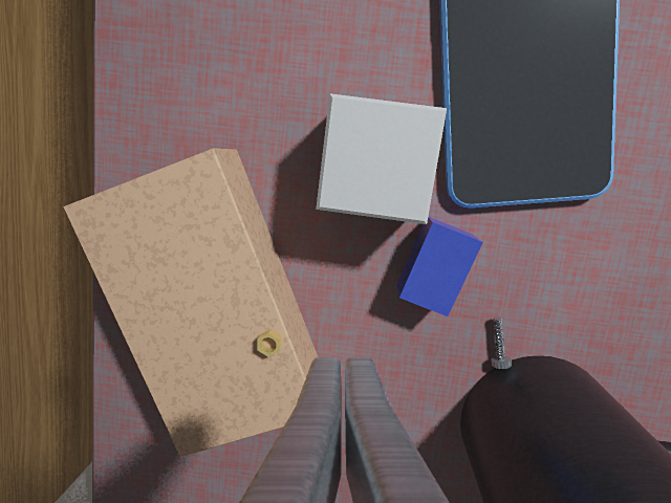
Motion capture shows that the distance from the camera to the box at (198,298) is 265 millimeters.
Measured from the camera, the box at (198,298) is 265 millimeters away.
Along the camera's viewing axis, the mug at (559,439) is 223 millimeters out.
